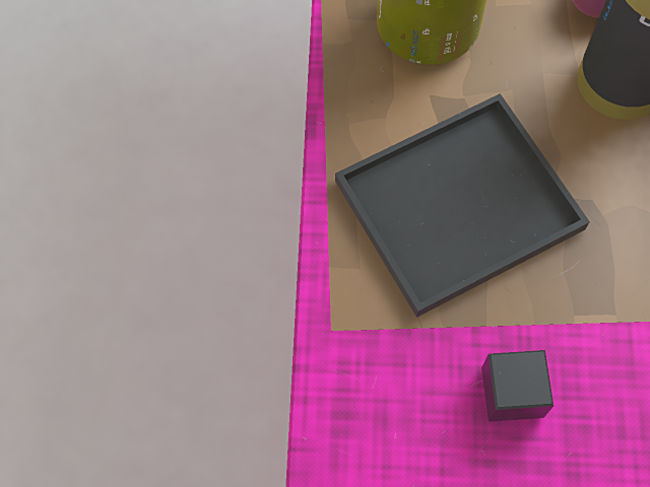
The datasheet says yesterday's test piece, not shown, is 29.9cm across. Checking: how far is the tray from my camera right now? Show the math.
Physical size ≈ 11.6 cm
Endpoints: (374, 246), (545, 157)
Size in the image = sqrt((545 - 374)^2 + (246 - 157)^2) = 193 px
Focal length ≈ 1000 px
Depth = focal length * physical size / size in the image = 1000 * 11.6 / 193 = 60.1 cm
